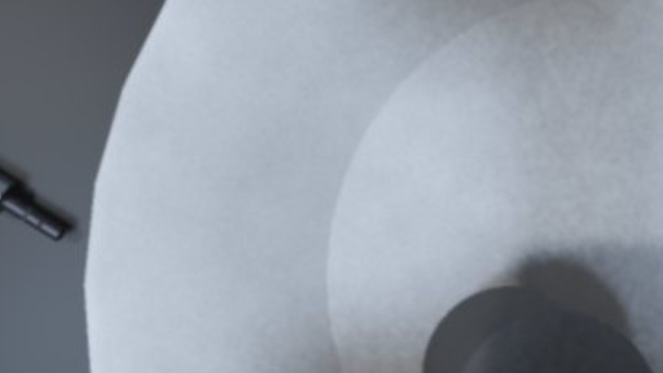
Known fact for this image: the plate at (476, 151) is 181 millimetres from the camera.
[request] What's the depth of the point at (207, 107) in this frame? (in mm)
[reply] It's 161 millimetres away.
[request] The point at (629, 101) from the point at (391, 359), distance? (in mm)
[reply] 102 millimetres
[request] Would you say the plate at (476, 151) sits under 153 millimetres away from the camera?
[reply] No
